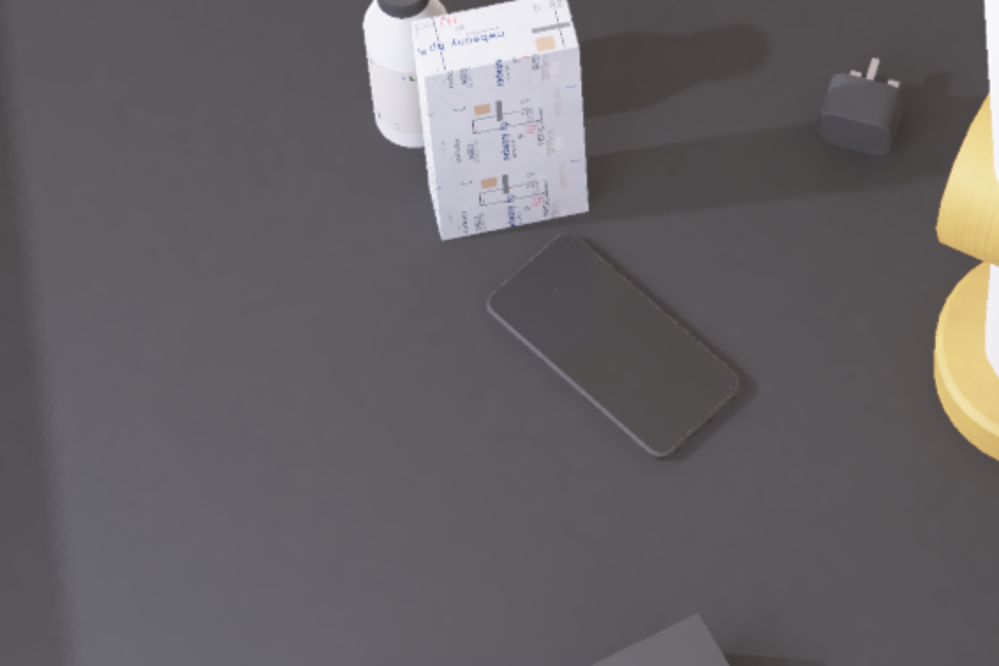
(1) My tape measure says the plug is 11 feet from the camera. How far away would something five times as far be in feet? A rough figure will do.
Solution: 55 feet
